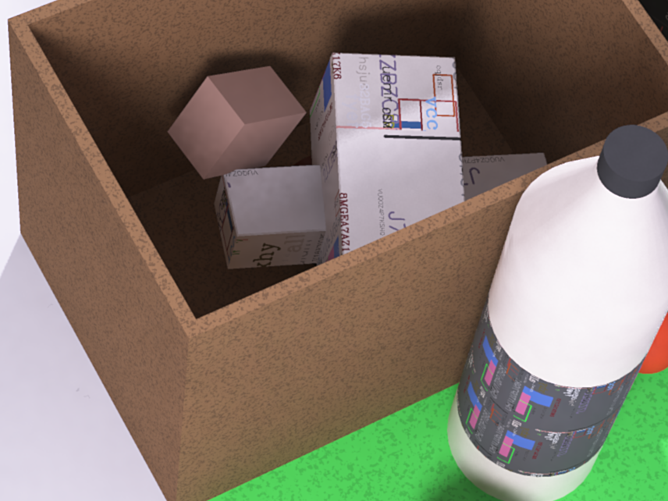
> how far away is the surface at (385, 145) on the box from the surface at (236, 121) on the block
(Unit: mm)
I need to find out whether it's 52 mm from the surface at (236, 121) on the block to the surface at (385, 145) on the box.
81
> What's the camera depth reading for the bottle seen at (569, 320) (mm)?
1083
